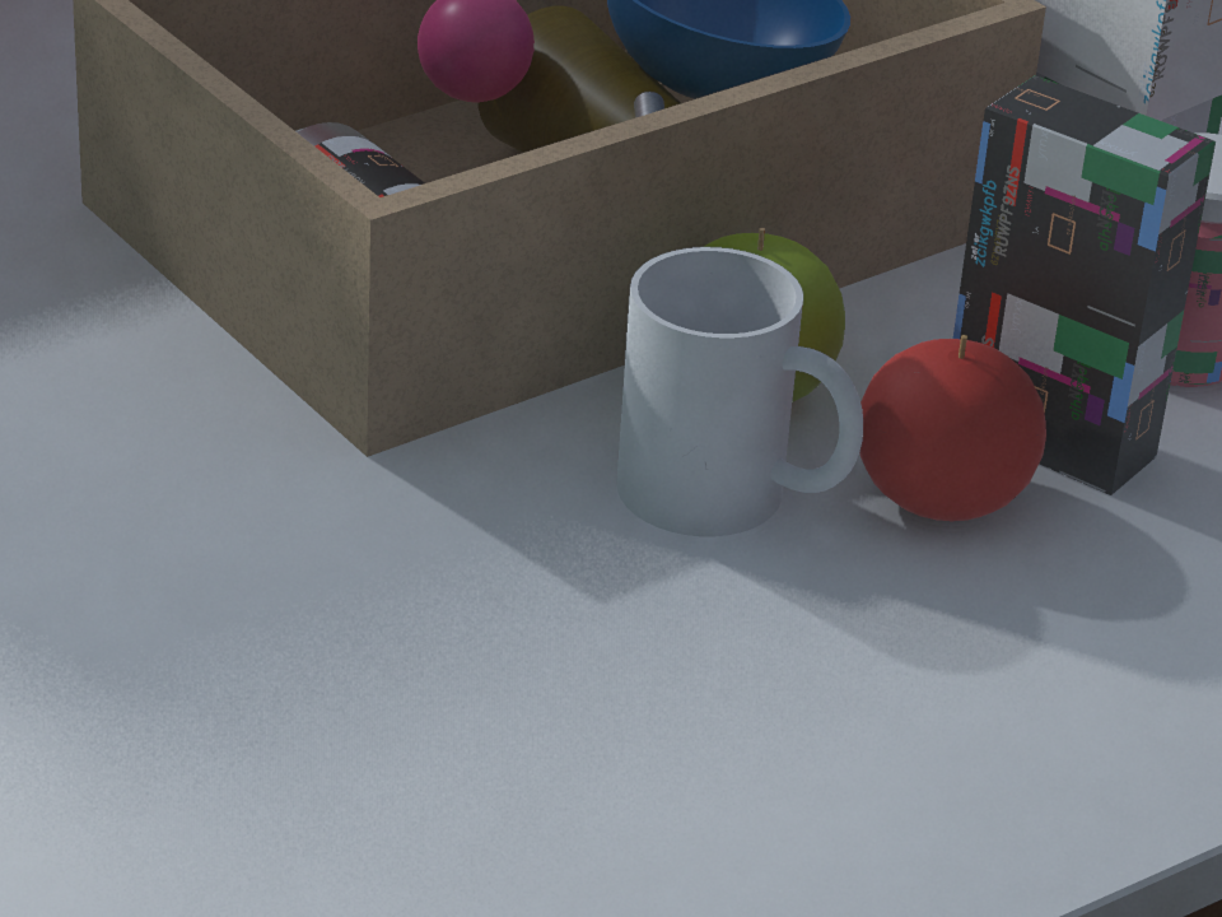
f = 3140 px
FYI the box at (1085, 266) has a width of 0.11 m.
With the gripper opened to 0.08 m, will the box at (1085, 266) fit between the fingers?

Nope

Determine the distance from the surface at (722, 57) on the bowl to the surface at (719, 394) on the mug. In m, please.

Straight-line distance, the surface at (722, 57) on the bowl to the surface at (719, 394) on the mug: 0.29 m.

